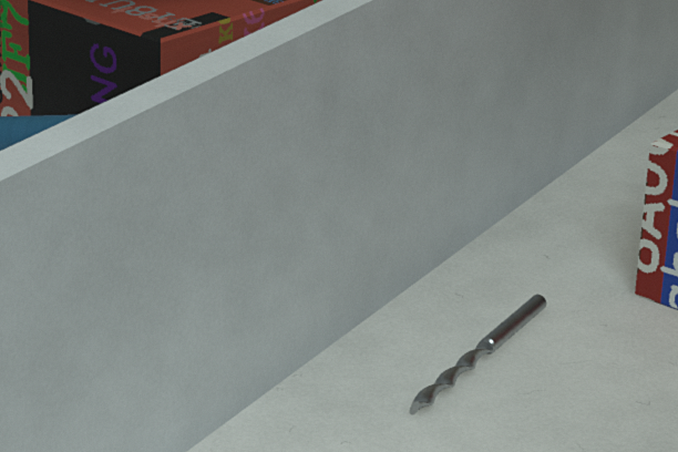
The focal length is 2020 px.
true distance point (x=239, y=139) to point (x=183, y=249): 2.5 cm
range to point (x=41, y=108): 53.4 cm
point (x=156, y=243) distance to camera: 36.8 cm
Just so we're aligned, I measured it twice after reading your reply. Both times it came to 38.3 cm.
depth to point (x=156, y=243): 38.3 cm
